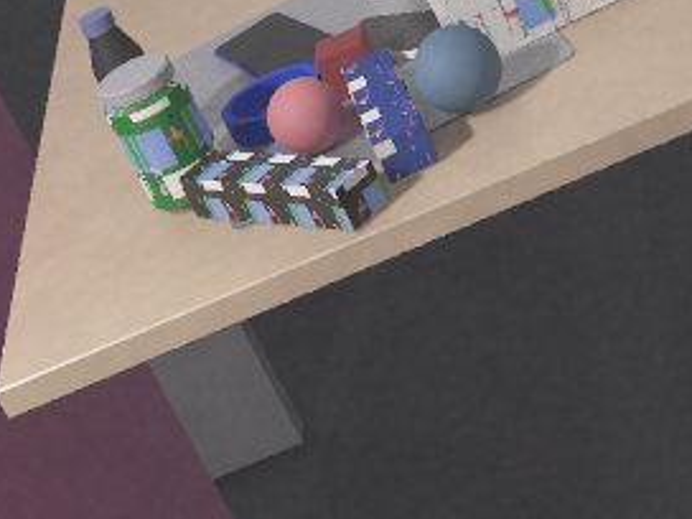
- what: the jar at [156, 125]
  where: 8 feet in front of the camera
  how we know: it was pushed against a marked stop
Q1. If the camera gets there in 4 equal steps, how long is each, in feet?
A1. 2

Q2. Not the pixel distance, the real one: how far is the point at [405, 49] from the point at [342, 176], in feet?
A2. 0.8

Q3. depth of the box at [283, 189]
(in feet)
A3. 7.7

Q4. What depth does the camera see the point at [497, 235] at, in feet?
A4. 13.2

